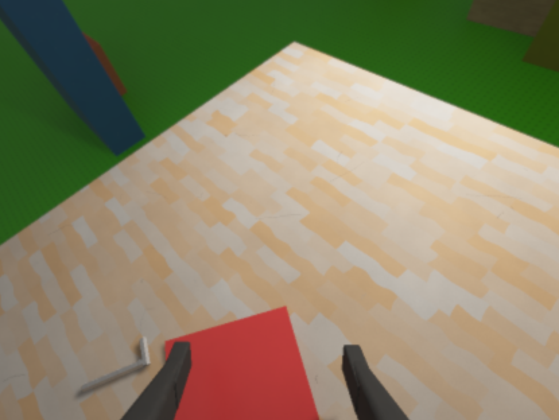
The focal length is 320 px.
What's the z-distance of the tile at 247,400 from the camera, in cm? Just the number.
16.9
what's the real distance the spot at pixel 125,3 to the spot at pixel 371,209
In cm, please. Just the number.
255.4
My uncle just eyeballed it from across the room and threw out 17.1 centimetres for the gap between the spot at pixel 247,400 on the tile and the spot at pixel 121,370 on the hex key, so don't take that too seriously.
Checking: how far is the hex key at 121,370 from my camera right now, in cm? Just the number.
18.1
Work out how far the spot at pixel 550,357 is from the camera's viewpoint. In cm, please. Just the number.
17.1
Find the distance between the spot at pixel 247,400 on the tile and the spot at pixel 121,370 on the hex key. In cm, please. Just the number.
7.8
